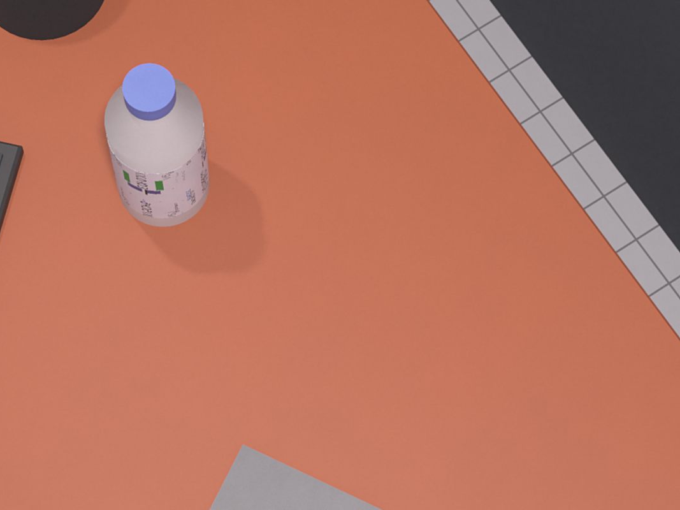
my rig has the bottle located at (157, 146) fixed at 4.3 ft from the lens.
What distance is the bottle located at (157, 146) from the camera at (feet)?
4.3 ft
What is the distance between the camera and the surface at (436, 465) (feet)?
~4.5 ft
